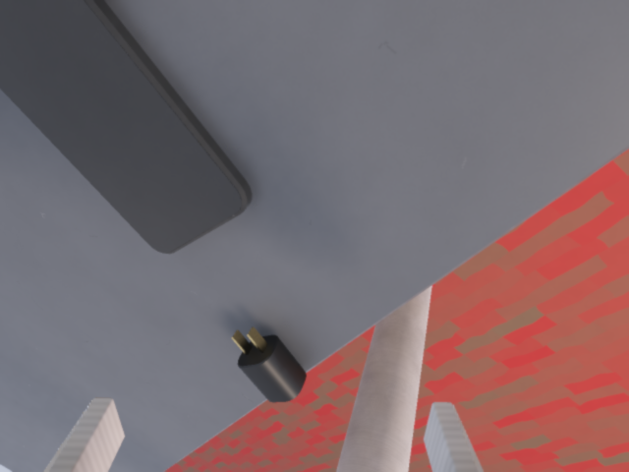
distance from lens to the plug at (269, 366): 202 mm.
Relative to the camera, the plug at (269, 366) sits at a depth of 202 mm.
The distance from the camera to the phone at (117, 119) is 155 mm.
